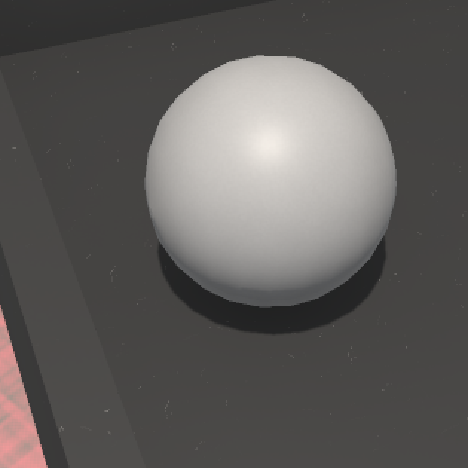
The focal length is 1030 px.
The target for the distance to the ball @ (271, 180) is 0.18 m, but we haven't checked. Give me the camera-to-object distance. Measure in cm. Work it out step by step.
Actual span ~ 6.3 cm
Endpoints: (146, 181), (395, 181)
Span in the image = 395 - 146 = 249 px
Depth = focal length * actual span / span in the image = 1030 * 6.3 / 249 = 26.1 cm
